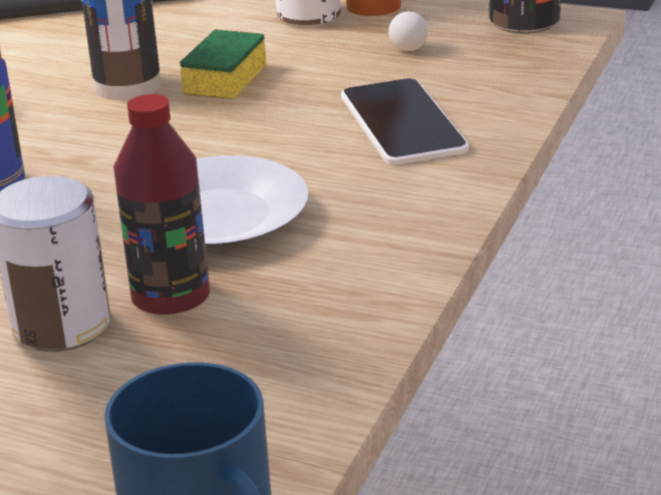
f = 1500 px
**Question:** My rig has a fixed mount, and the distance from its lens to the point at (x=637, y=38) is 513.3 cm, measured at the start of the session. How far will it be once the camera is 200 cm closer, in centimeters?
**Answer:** It works out to 313.3 cm.

